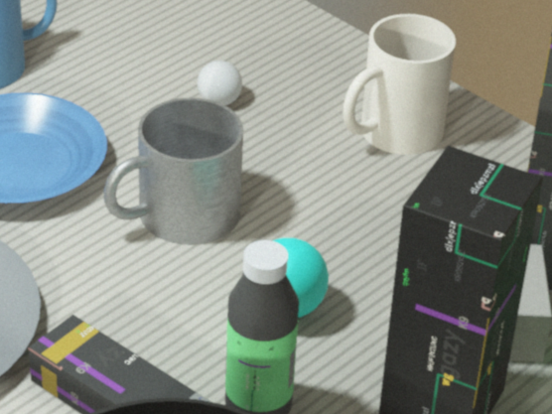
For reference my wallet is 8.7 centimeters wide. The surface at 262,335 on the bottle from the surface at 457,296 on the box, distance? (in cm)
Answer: Roughly 13.9 centimeters in a straight line.
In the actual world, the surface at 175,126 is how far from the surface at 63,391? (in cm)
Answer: They're about 27.1 centimeters apart.
